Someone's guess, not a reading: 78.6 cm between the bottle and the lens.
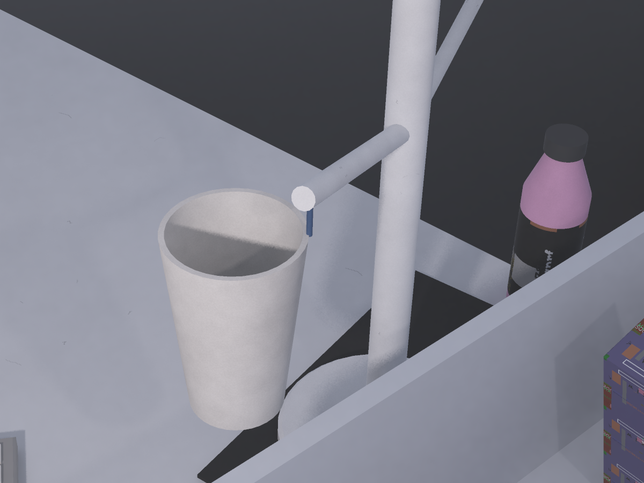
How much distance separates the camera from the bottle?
around 91.4 cm
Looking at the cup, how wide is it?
around 6.4 cm
